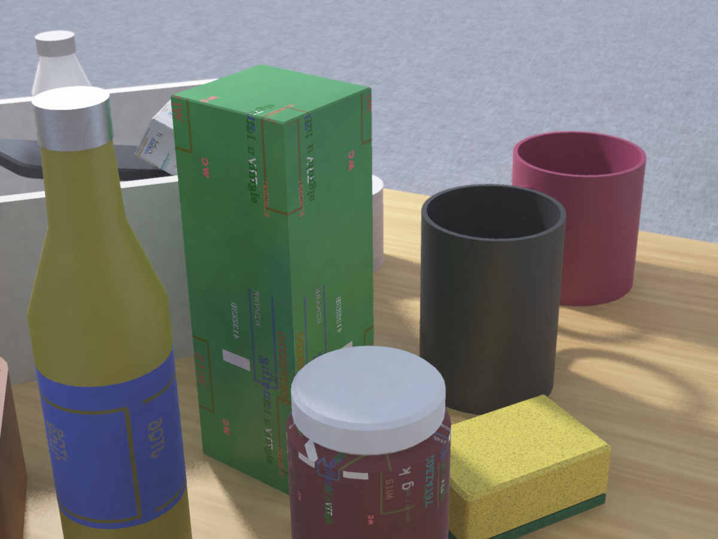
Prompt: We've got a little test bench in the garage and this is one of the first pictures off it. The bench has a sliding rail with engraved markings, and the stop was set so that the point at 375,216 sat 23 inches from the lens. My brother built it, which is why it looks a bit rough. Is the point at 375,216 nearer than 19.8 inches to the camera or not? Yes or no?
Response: No

